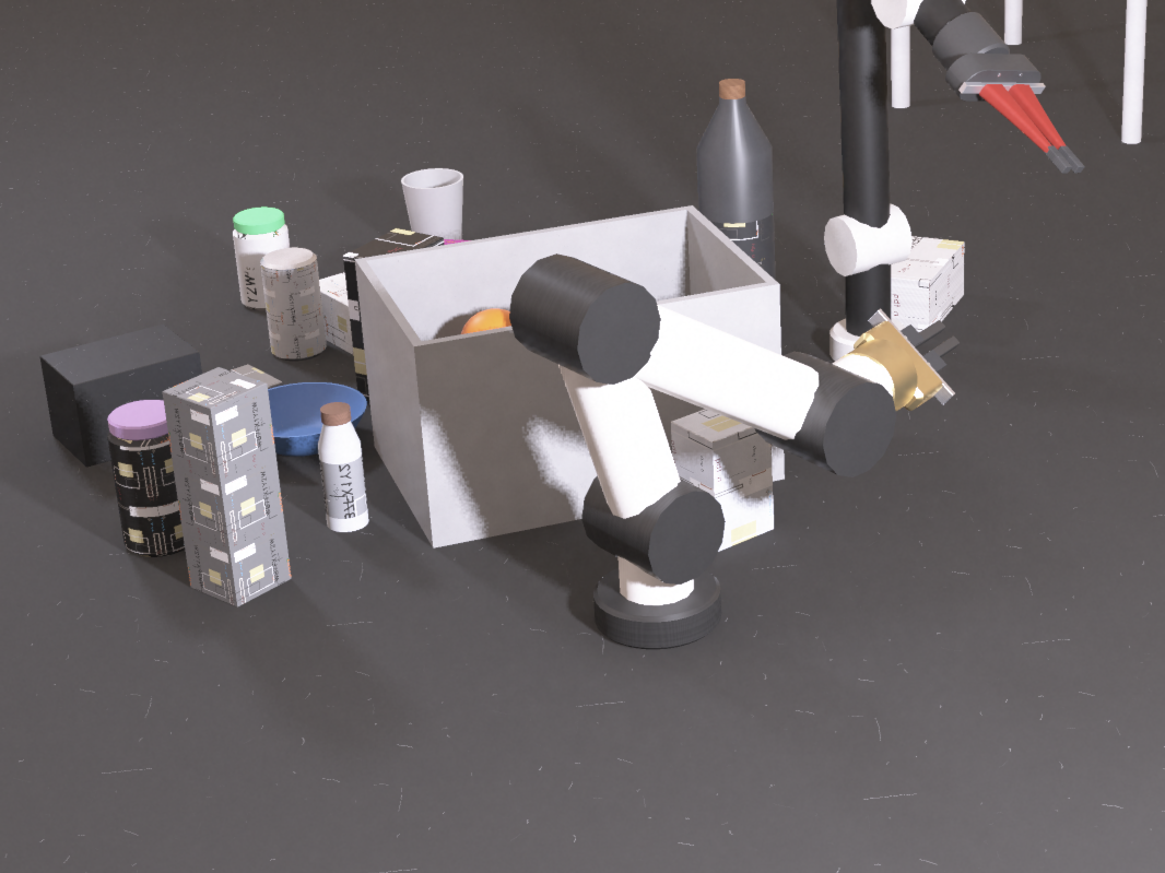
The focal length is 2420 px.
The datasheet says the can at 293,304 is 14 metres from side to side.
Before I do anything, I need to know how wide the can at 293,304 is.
I think there's been a mix-up: it looks like 0.07 metres, not 14 metres.
